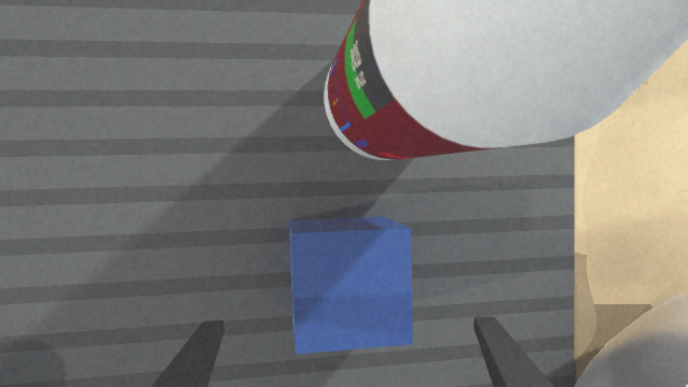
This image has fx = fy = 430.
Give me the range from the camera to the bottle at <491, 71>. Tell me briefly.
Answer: Around 0.068 meters.
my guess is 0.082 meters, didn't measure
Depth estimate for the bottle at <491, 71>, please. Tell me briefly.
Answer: 0.068 meters or so.
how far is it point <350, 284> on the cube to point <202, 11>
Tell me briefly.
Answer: roughly 0.127 meters
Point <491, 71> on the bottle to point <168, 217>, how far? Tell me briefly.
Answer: Straight line: 0.153 meters.
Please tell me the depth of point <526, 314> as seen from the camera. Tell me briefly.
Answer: 0.208 meters or so.
